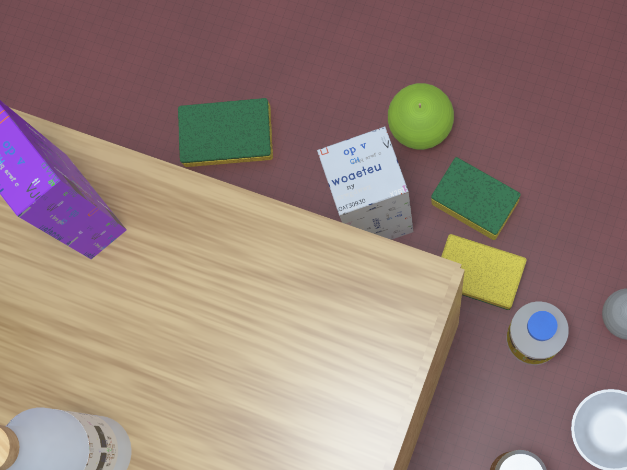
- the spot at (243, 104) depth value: 1353 mm
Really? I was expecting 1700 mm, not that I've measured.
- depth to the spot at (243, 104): 1353 mm
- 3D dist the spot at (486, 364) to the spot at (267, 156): 354 mm
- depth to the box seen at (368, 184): 1133 mm
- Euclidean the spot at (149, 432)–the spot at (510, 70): 663 mm
